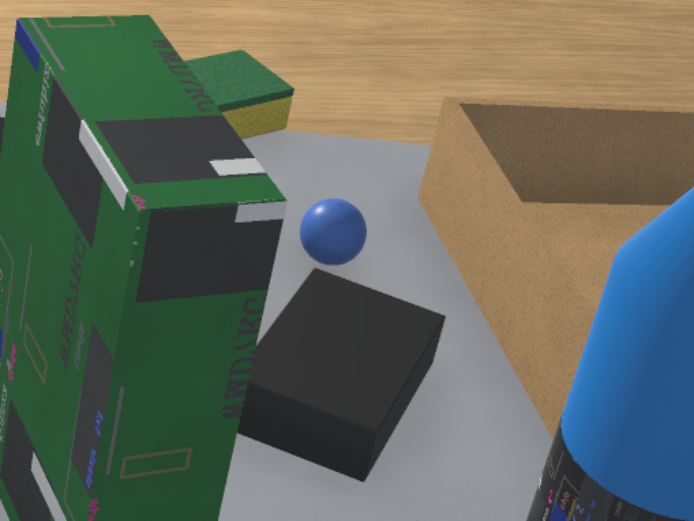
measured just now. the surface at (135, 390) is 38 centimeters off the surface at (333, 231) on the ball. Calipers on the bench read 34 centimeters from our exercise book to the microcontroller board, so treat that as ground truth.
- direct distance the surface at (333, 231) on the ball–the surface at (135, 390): 38 centimeters
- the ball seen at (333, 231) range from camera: 115 centimeters
